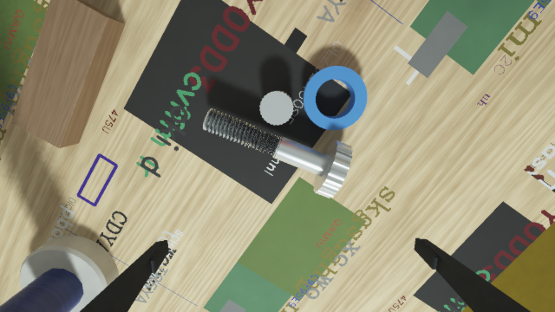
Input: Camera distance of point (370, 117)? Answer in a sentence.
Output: The distance between the lens and point (370, 117) is 9.9 in.
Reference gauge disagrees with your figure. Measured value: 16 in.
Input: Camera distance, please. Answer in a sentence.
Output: The distance from the camera to point (370, 117) is 16 in.
